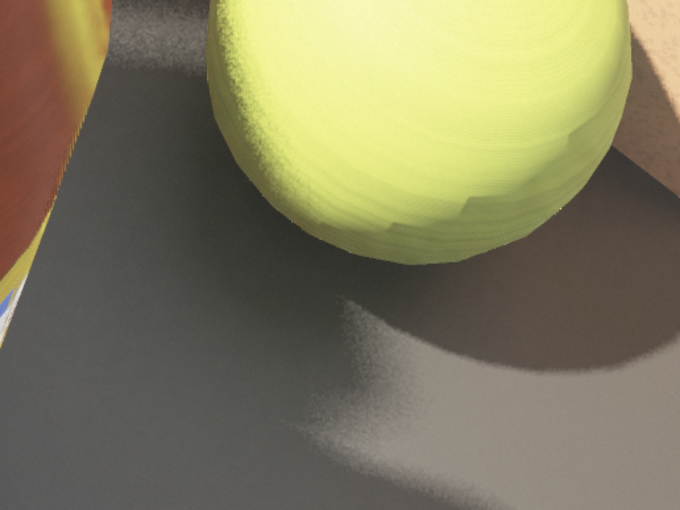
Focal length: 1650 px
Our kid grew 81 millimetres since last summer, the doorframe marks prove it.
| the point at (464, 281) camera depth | 320 millimetres |
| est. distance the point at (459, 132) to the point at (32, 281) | 83 millimetres |
